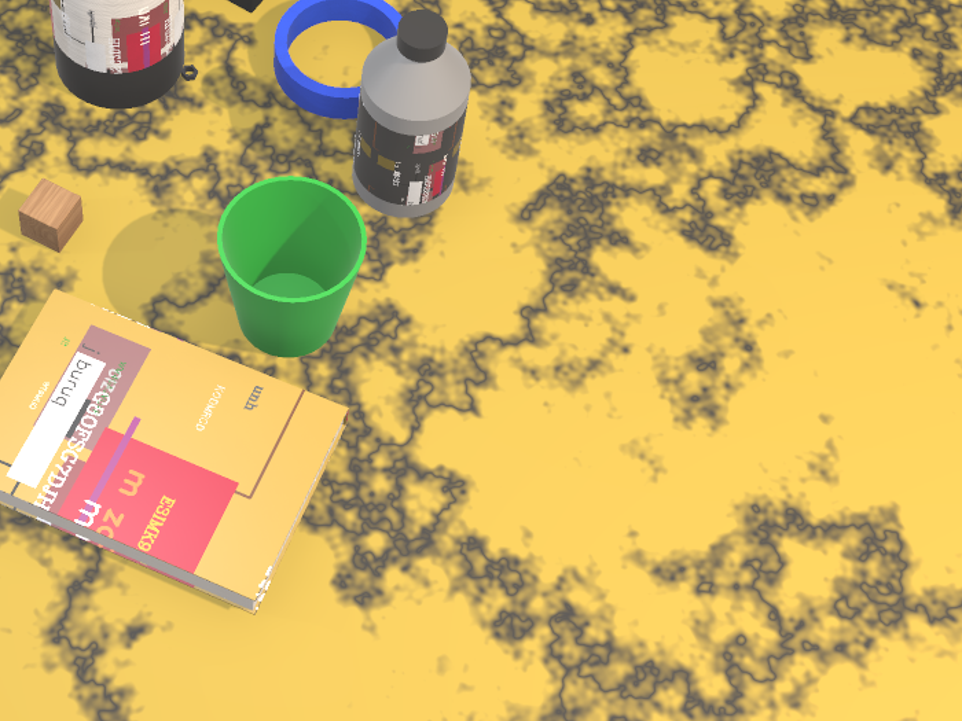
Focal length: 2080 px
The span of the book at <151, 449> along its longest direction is 0.2 metres.
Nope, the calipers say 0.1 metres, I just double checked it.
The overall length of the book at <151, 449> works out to 0.1 metres.
